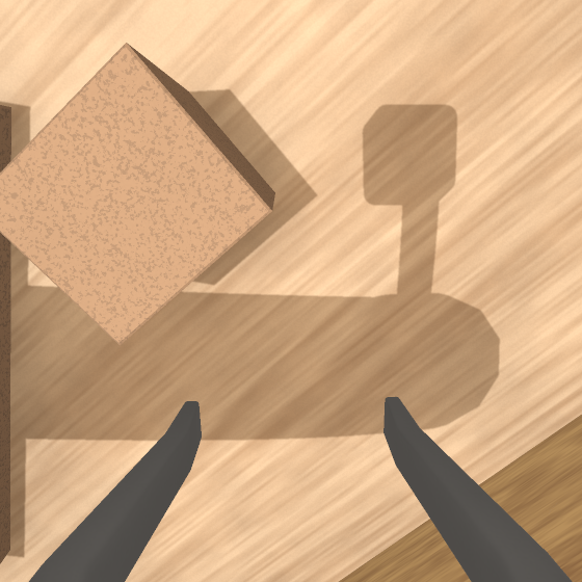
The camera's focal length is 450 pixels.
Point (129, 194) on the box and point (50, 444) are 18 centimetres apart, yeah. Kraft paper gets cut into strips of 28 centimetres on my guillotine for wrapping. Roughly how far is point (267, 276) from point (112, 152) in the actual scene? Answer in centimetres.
11 centimetres
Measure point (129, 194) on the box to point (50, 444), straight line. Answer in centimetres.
18 centimetres
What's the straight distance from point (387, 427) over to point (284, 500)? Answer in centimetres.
14 centimetres
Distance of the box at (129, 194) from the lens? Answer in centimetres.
13 centimetres
